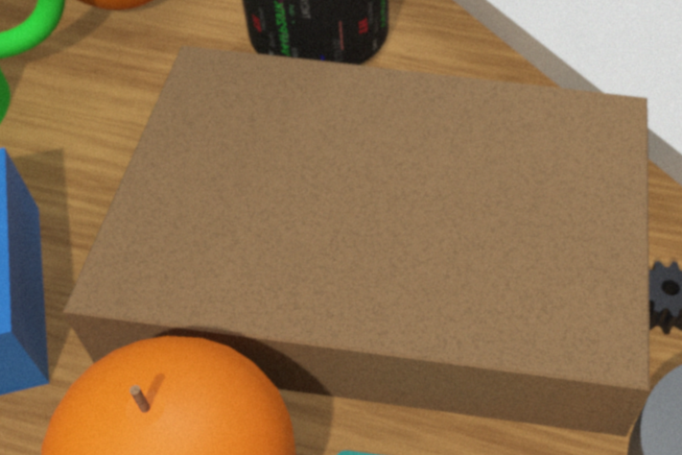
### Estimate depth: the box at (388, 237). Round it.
28 cm

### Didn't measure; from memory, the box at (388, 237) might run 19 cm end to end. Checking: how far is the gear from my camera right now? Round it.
30 cm

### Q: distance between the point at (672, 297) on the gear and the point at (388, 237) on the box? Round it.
10 cm

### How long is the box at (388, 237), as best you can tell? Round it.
18 cm

